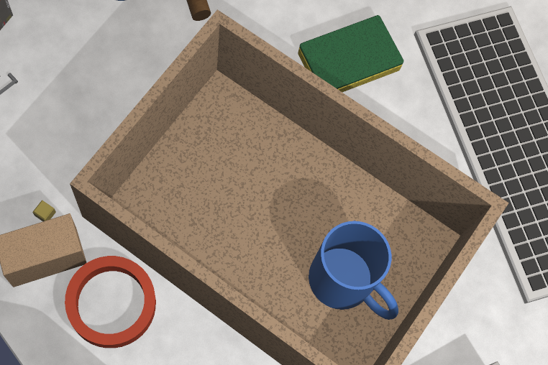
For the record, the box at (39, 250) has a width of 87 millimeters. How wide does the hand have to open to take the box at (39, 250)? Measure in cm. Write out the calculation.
Physical span ≈ 8.7 cm (your figure)
There's nothing to calculate: the width is 8.7 cm.
